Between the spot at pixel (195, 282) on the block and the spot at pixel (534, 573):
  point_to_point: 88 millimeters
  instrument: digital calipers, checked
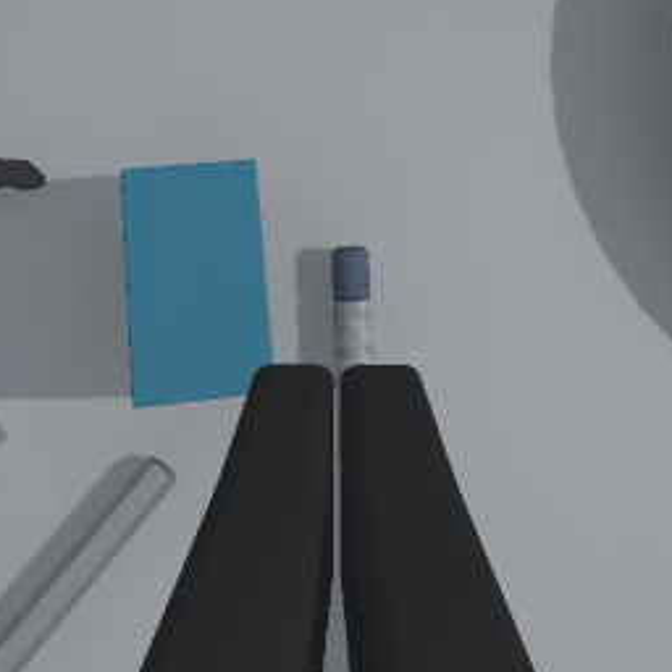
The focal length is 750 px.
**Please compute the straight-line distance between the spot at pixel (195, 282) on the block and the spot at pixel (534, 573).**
88 millimeters

